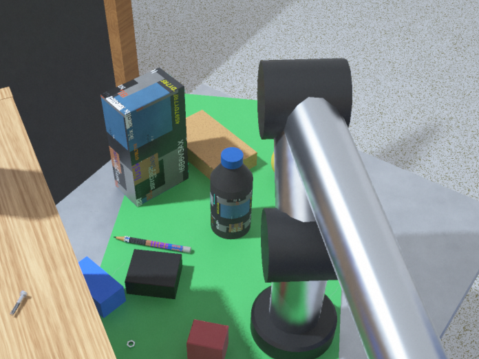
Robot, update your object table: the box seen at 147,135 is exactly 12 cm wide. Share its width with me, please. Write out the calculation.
Real size = 12.0 cm (your figure)
Answer: 12.0 cm
